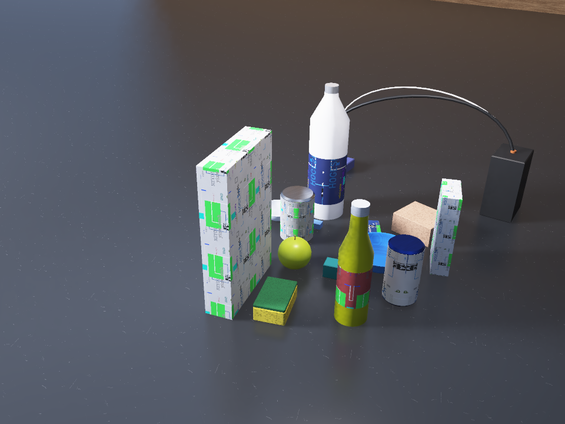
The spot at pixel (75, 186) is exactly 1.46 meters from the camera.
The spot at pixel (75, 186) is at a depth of 1.46 meters.
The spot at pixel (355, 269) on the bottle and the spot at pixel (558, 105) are 1.55 meters apart.
